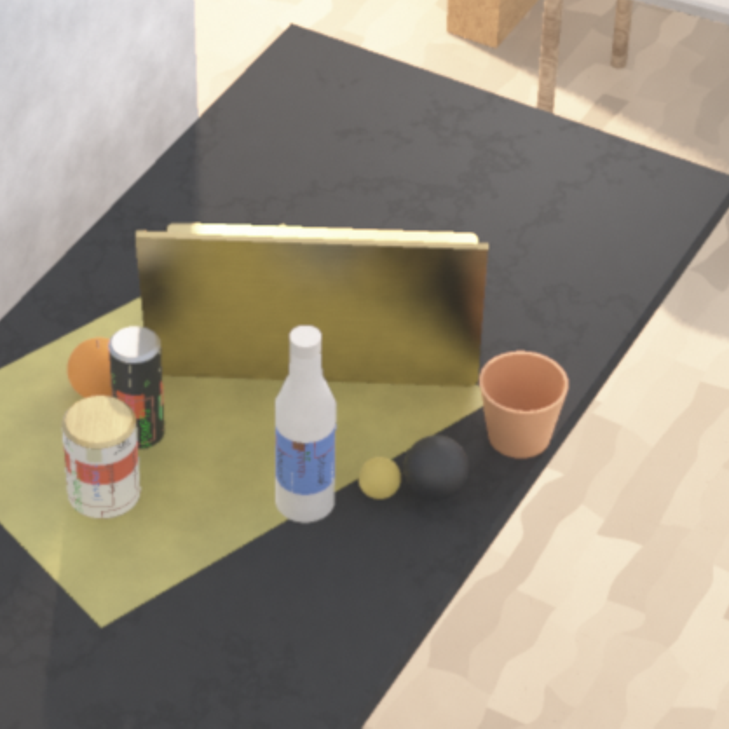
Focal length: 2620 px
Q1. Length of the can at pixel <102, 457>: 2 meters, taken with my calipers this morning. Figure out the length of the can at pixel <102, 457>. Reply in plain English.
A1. I think there's been a mix-up: it looks like 0.12 meters, not 2 meters.

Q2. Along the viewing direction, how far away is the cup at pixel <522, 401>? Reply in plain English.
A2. 2.77 meters or so.

